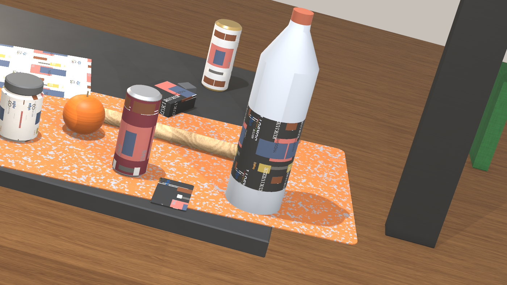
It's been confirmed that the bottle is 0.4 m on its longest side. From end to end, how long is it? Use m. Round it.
0.4
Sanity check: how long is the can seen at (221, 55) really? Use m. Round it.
0.2
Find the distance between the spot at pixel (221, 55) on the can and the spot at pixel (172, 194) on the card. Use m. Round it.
0.6
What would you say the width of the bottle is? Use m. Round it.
0.1
